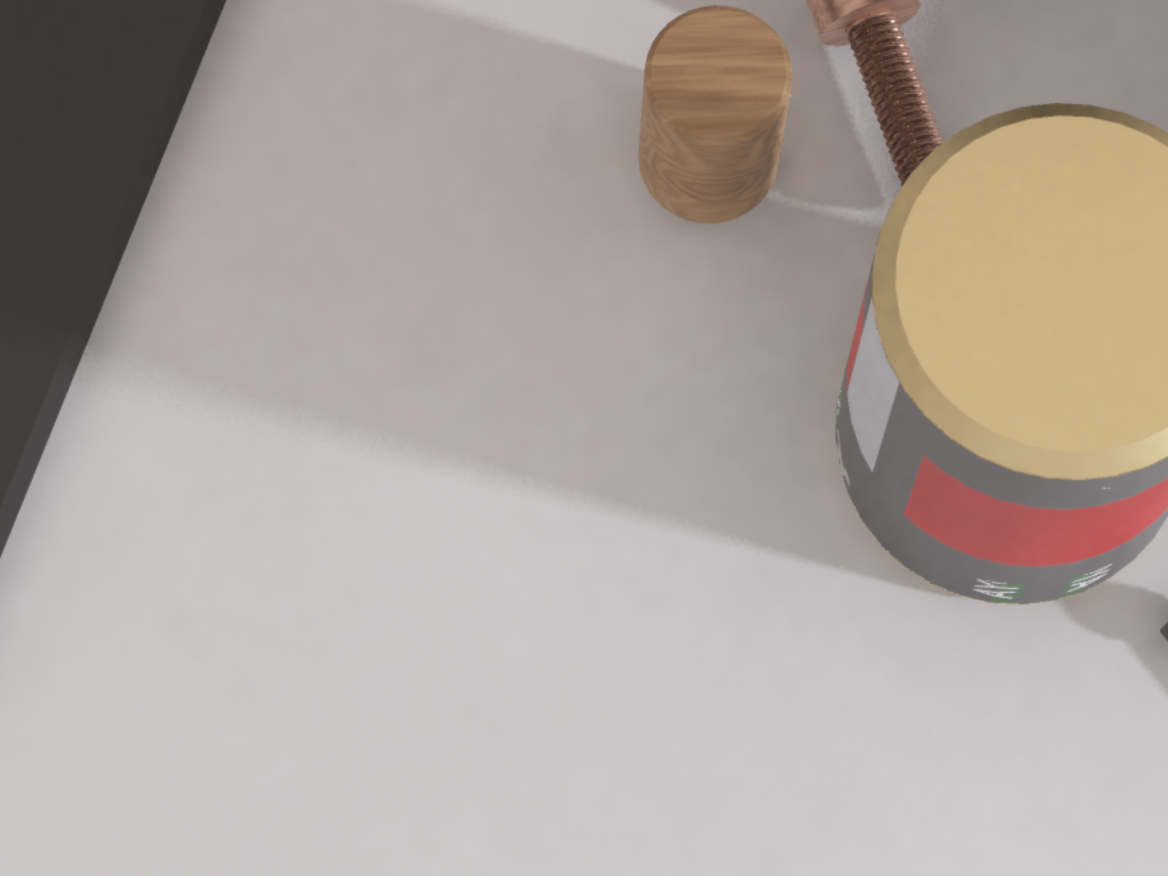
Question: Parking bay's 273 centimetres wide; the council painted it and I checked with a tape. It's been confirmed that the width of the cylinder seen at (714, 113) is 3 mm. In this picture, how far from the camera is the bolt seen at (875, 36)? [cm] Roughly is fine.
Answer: 93 centimetres.

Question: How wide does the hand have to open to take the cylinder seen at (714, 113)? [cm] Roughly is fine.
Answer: Roughly 3 centimetres. The 3 mm figure must have the wrong number or unit.

